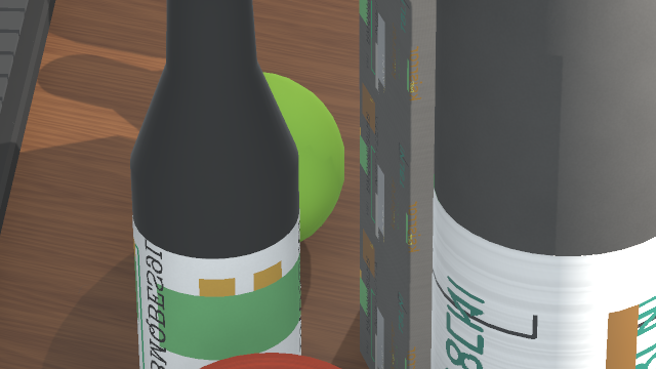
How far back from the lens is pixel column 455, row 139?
Approx. 1.05 m

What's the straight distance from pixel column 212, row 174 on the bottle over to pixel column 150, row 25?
Approx. 0.381 m

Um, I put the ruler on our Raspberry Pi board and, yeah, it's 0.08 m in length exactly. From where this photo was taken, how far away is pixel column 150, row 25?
Approx. 1.475 m

